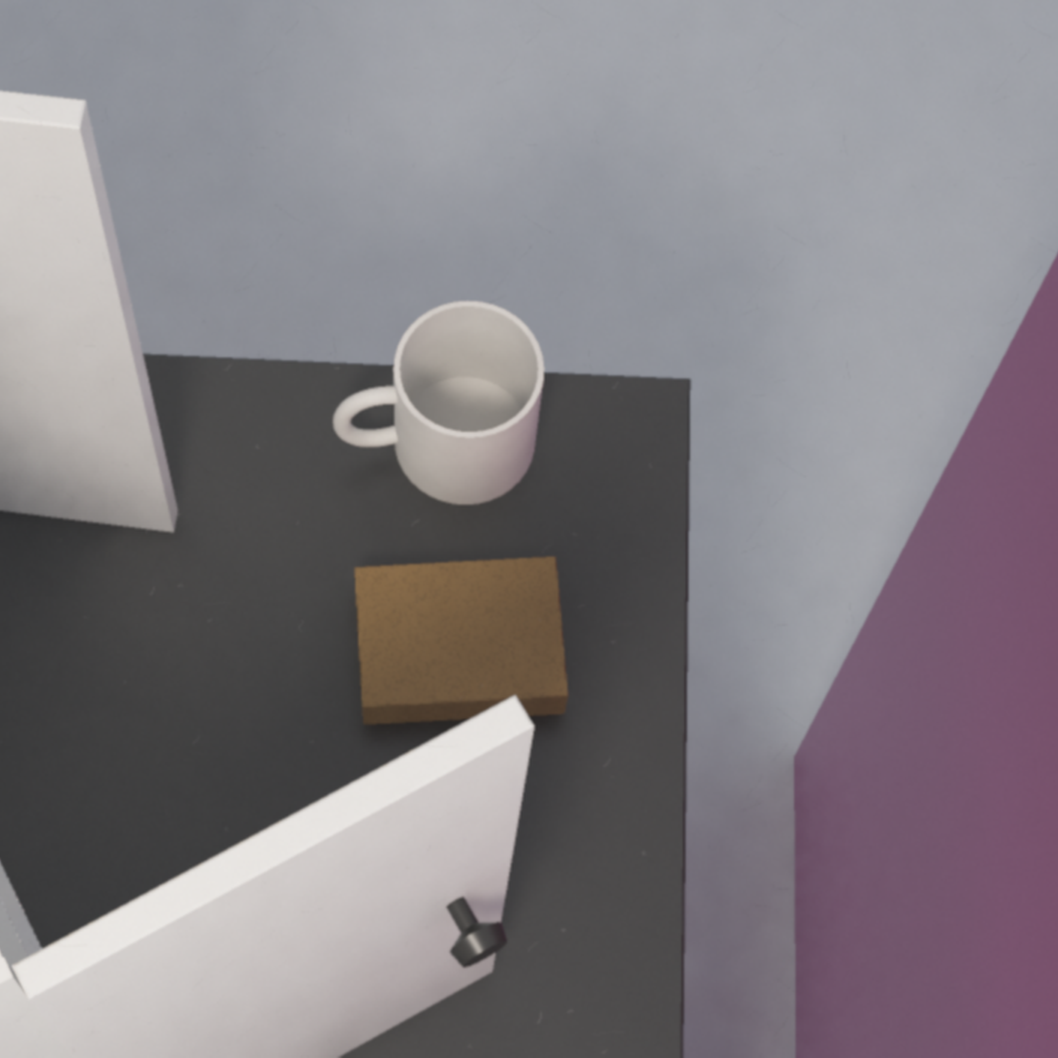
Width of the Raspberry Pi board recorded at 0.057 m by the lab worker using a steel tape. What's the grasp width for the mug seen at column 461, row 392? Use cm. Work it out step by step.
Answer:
Distance ≈ 146.7 cm
Endpoints: (394, 355), (533, 445)
Size in the image = √((533 − 394)² + (445 − 355)²) = 166 px
Focal length ≈ 2550 px
Real size = distance × size in the image ÷ focal length = 146.7 × 166 ÷ 2550 = 9.5 cm
